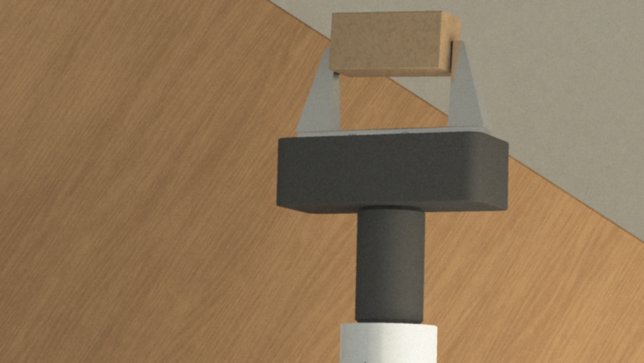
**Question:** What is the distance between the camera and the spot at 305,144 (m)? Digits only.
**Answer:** 1.29

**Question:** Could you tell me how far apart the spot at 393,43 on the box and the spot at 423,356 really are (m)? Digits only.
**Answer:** 0.19

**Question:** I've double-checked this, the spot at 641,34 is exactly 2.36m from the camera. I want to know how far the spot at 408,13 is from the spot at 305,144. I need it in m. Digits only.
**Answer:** 0.1

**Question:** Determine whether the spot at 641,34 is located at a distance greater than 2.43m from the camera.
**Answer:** no

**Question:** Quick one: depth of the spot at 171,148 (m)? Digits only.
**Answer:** 1.43

